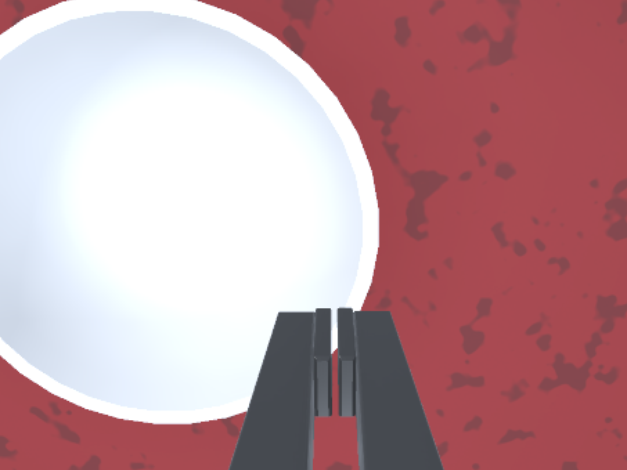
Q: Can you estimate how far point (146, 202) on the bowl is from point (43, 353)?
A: 3.8 cm.
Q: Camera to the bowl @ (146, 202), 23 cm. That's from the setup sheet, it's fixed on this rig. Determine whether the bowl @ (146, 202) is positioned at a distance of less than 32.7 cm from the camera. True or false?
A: True.
